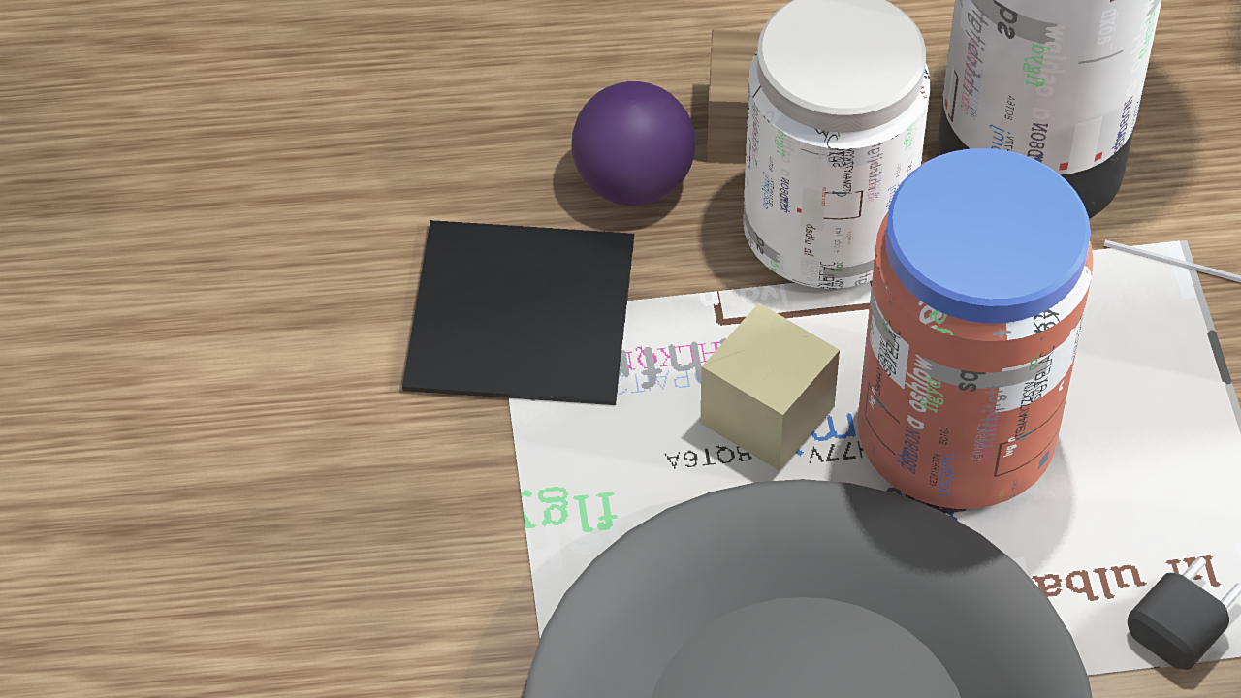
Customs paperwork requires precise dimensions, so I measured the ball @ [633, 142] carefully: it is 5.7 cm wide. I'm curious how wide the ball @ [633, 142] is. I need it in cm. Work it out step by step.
True span ≈ 5.7 cm (your figure)
No estimate is needed, so the answer is 5.7 cm.
